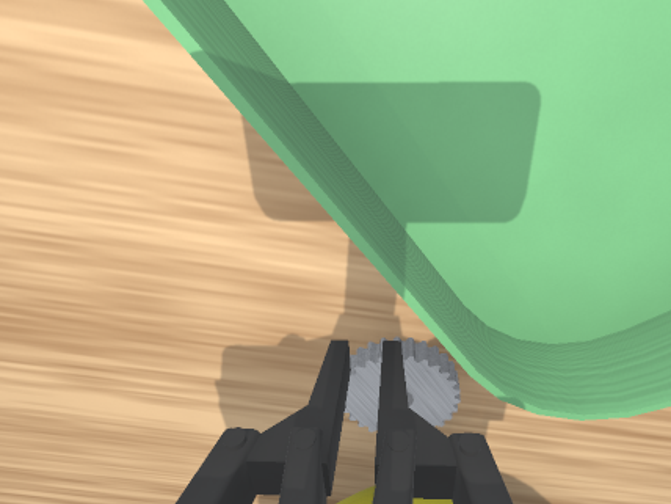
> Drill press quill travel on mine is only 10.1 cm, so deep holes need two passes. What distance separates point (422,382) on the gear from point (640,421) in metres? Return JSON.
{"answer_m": 0.097}
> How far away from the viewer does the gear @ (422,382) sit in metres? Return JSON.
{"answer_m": 0.137}
